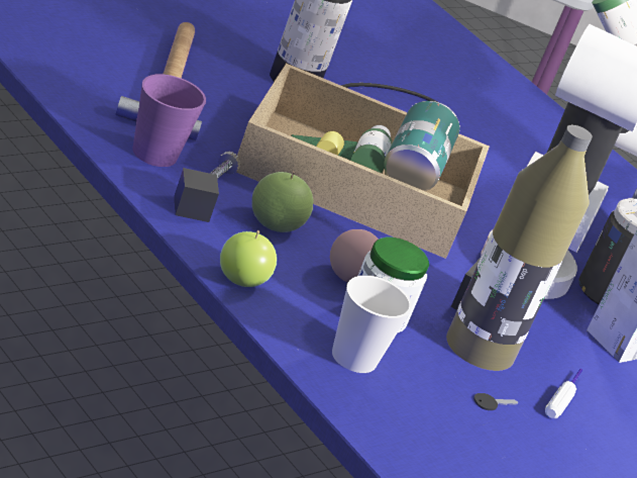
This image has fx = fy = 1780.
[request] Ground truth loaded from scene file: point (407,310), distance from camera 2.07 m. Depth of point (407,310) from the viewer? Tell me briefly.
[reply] Depth: 2.07 m.
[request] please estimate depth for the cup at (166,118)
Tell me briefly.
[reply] The depth is 2.28 m.
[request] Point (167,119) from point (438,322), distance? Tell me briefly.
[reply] Straight line: 0.43 m.
